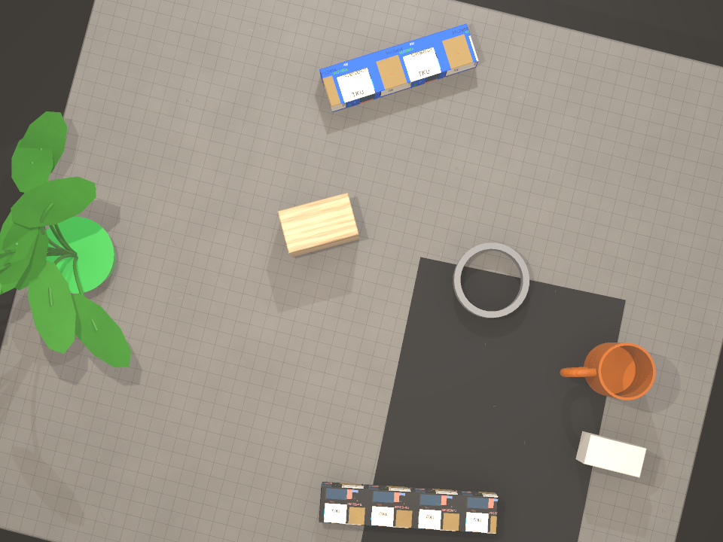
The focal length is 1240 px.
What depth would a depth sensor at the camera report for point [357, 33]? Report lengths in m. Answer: 1.55 m
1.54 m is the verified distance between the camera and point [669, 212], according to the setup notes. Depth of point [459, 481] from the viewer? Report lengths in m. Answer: 1.52 m
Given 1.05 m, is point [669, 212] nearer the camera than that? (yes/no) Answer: No
